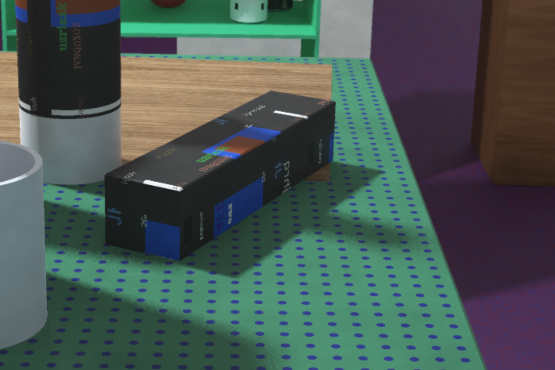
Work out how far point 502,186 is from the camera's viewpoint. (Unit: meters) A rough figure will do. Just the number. 3.33
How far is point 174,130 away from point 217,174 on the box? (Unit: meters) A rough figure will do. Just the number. 0.19
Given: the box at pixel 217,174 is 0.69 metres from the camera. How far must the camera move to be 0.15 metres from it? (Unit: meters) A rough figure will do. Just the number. 0.54
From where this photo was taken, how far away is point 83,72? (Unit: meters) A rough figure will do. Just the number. 0.75
